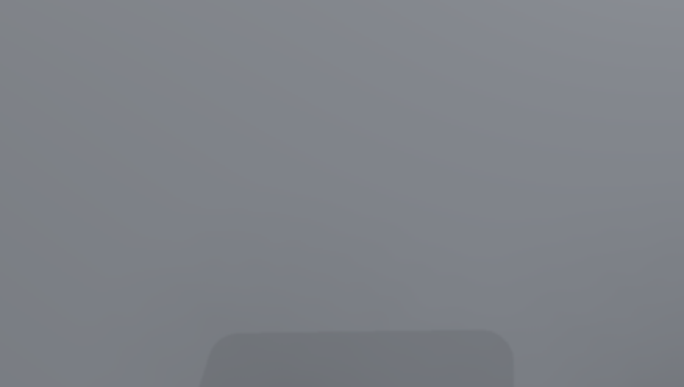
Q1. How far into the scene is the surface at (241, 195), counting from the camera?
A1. About 168 millimeters.

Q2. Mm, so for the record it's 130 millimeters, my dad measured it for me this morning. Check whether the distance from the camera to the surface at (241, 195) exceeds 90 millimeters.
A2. Yep.

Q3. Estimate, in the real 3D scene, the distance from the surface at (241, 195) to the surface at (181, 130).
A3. About 12 millimeters.

